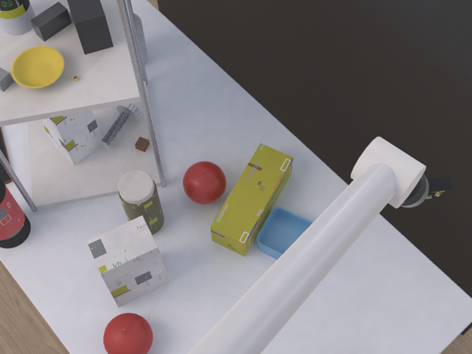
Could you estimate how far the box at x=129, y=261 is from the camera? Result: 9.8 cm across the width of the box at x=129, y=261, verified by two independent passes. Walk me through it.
Physical size = 9.8 cm (your figure)
Endpoints: (101, 274), (158, 248)
Size in pixels = sqrt((158 - 101)**2 + (274 - 248)**2) = 63 px
Focal length ~ 670 px
Depth = focal length * physical size / size in pixels = 670 * 9.8 / 63 = 104.2 cm
